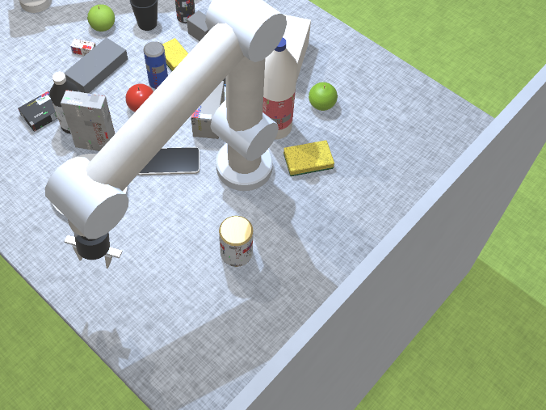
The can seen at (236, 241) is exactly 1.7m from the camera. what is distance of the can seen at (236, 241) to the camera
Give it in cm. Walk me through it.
Distance from the camera = 170.0 cm (given)
Answer: 170.0 cm
